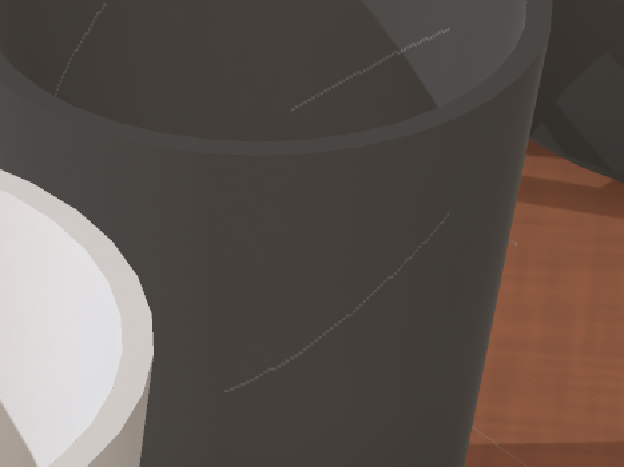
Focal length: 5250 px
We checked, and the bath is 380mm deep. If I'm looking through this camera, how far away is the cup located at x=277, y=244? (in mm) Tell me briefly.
Its depth is about 596mm.
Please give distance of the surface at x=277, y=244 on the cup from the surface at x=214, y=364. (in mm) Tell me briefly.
Just about 20mm.
